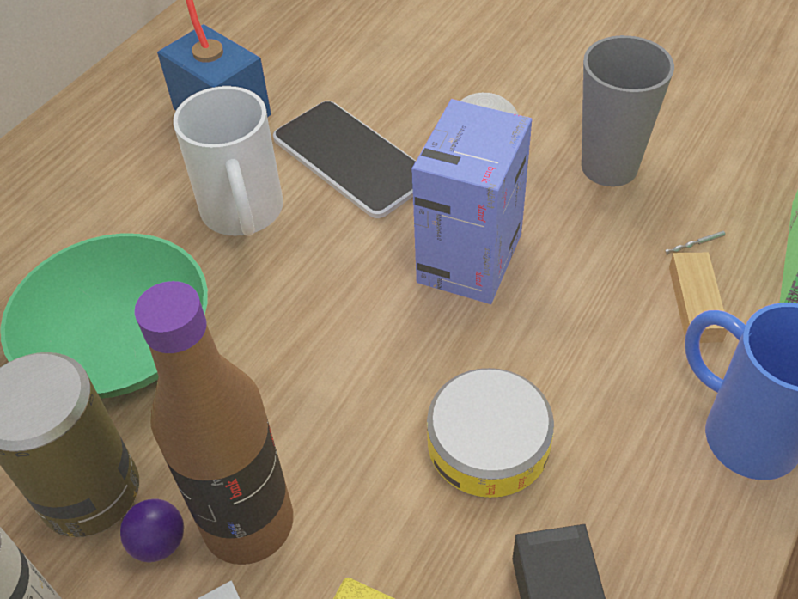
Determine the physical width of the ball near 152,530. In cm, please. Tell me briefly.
Somewhere near 3.7 centimetres.
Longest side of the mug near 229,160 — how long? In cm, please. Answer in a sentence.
That's around 12.3 centimetres.
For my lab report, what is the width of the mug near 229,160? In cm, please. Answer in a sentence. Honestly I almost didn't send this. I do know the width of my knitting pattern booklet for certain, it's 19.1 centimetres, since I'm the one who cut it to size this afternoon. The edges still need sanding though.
It measures about 6.9 centimetres.
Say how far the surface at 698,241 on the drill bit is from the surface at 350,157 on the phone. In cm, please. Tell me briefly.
Around 30.6 centimetres, point to point.
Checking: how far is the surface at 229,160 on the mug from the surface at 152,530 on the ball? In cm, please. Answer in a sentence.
It comes to 28 centimetres.
